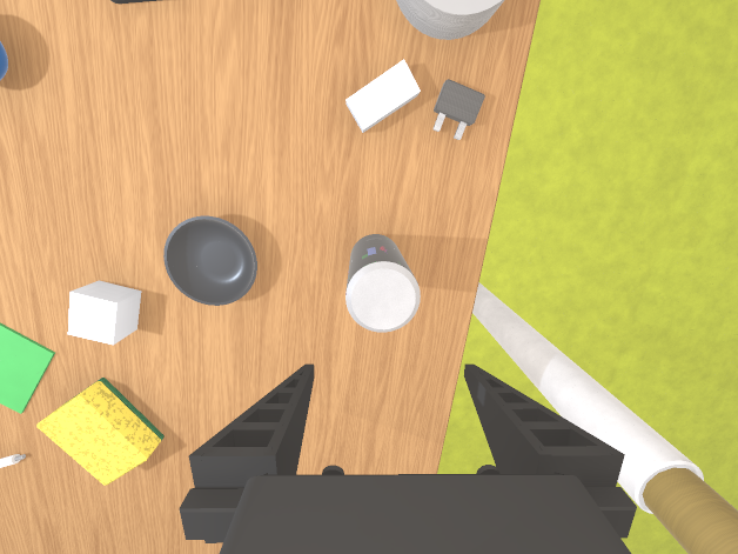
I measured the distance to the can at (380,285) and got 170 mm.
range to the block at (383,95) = 222 mm.
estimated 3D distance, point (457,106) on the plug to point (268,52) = 134 mm.
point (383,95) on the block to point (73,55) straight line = 210 mm.
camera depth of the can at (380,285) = 170 mm.
